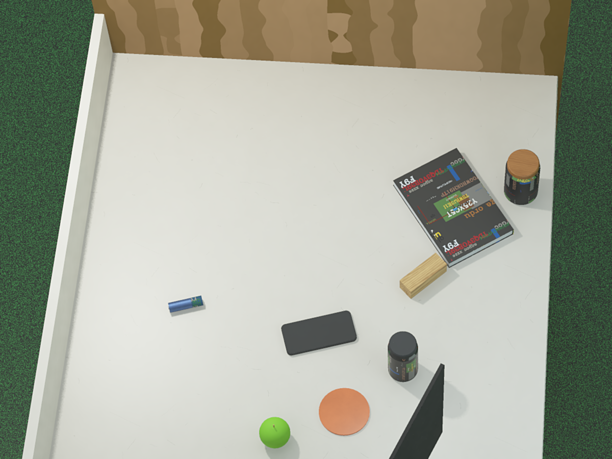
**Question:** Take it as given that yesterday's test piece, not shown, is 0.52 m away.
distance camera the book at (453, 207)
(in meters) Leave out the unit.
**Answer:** 4.44

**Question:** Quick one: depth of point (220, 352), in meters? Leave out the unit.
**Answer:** 4.33

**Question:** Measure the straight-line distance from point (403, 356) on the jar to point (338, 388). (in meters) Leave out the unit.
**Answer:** 0.17

